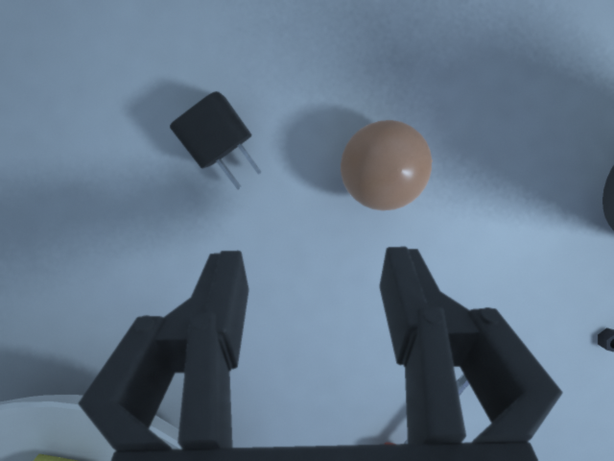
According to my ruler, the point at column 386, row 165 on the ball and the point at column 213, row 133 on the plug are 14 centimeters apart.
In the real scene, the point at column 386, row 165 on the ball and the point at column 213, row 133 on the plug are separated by 14 centimeters, point to point.
